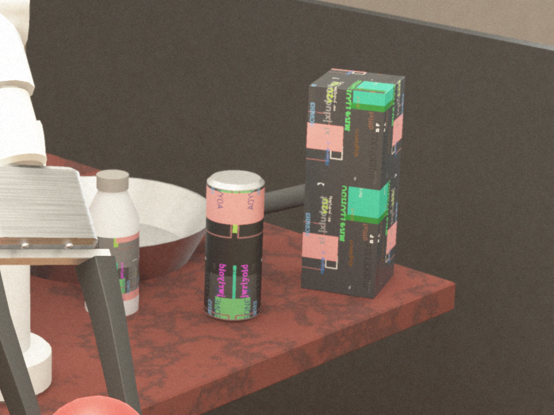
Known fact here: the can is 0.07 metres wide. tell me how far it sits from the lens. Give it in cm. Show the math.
Physical size = 7.0 cm, as given
Opposite edges: (205, 245), (262, 247)
Size in the image = sqrt((262 - 205)^2 + (247 - 245)^2) = 57 px
Focal length ≈ 1730 px
Distance from the camera = focal length * physical size / size in the image = 1730 * 7.0 / 57 = 212.5 cm
